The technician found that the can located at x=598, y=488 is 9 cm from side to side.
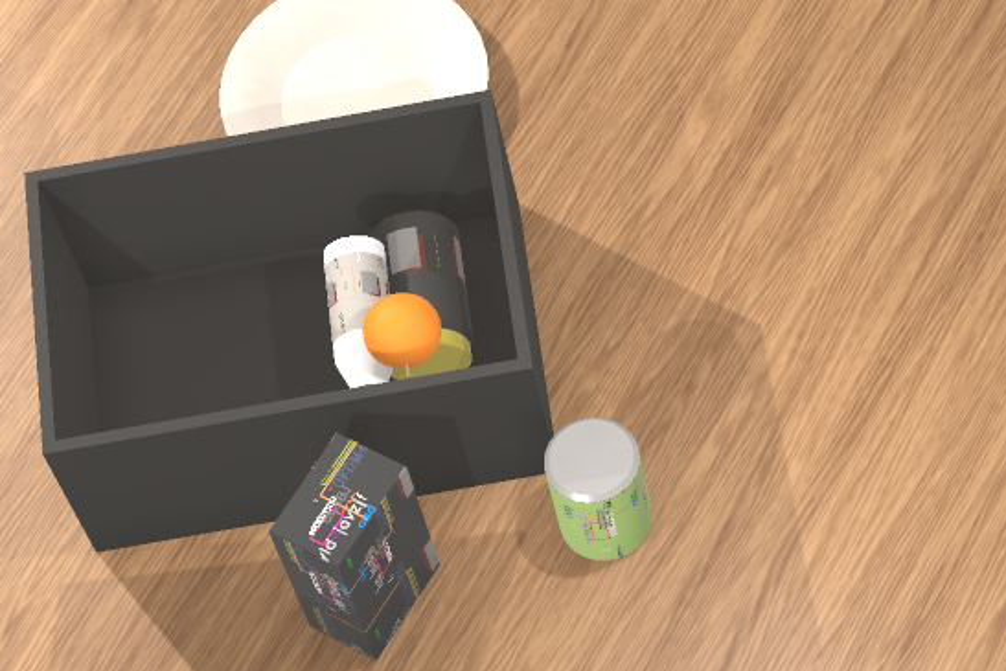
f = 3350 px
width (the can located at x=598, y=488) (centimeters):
9
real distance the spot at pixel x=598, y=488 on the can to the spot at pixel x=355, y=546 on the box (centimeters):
24
